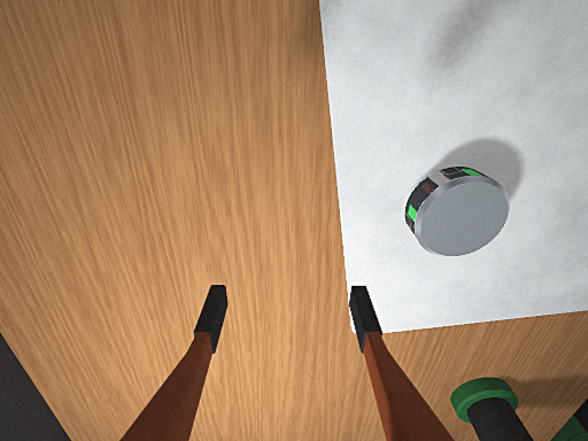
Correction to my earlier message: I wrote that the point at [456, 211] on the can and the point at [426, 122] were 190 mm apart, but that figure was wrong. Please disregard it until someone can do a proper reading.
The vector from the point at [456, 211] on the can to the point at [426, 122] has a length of 84 mm.
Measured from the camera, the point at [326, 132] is 255 mm away.
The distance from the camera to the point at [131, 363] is 406 mm.
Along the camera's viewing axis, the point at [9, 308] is 356 mm out.
